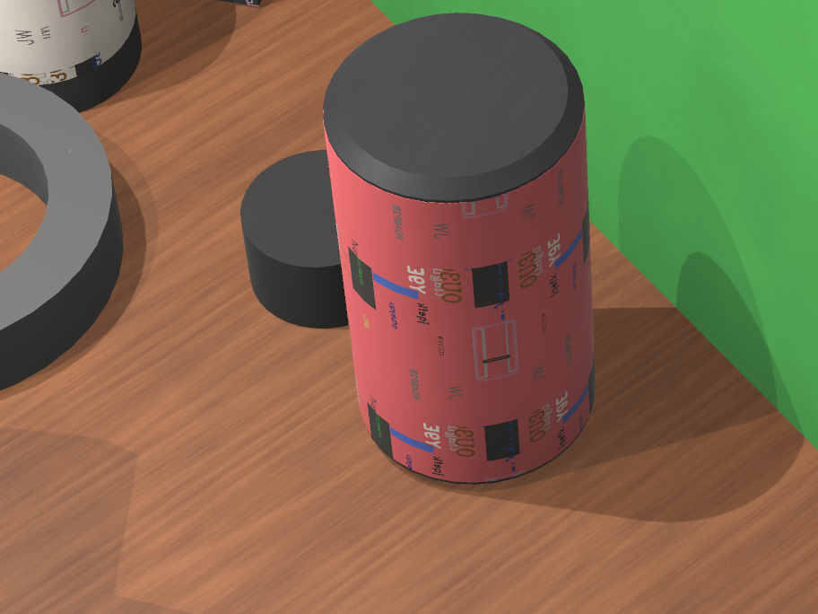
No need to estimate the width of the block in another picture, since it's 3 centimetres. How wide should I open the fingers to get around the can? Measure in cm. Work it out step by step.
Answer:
Distance from the camera ≈ 81.6 cm
Opposite edges: (341, 258), (589, 238)
Size in the image = sqrt((589 - 341)^2 + (258 - 238)^2) = 249 px
Focal length ≈ 3160 px
Physical size = distance from the camera * size in the image / focal length = 81.6 * 249 / 3160 = 6.4 cm
